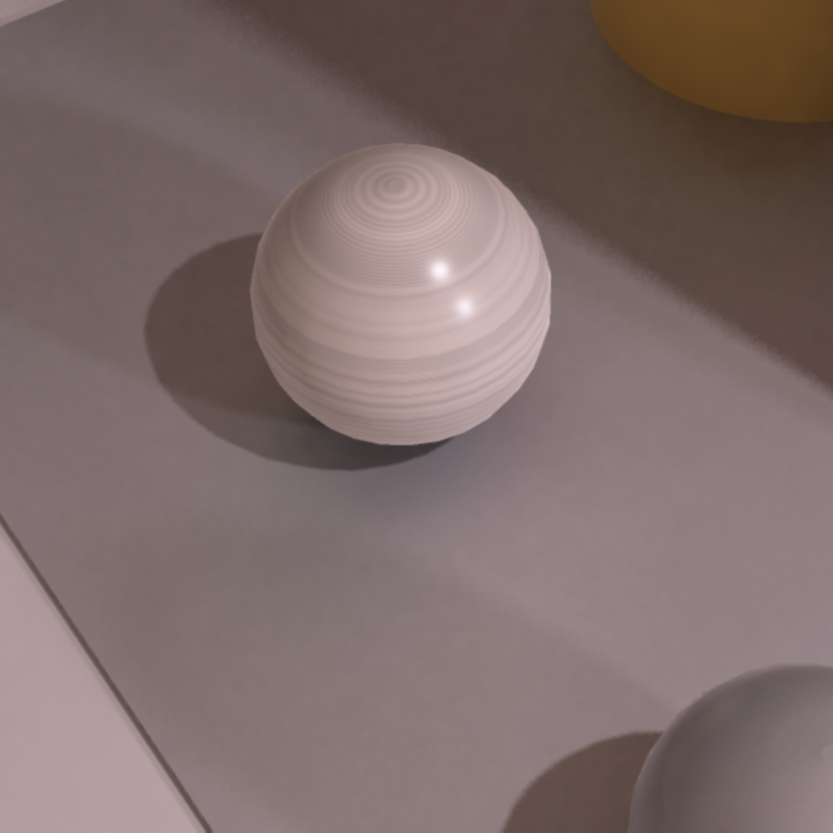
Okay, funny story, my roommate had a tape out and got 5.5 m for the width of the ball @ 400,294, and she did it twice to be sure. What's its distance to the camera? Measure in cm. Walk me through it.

5.5 m can't be right, so I'll go by the picture.
Physical size ≈ 5.5 cm
Edge pixels: (250, 294), (550, 294)
Size in pixels = 550 - 250 = 300 px
Focal length ≈ 1920 px
Distance = focal length × physical size / size in pixels = 1920 × 5.5 / 300 = 35.2 cm
